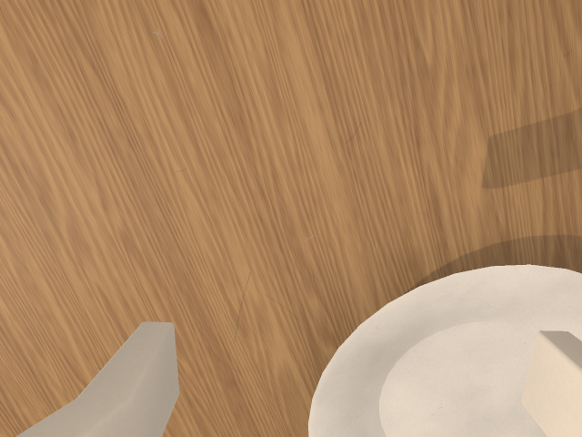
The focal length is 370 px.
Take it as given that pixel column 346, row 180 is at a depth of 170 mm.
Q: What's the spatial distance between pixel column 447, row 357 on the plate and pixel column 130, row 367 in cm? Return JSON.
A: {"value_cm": 17.1}
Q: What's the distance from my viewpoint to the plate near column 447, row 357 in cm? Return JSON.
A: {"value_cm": 19.2}
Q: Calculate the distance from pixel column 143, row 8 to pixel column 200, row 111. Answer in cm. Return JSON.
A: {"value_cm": 4.5}
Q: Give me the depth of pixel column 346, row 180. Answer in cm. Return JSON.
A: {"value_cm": 17}
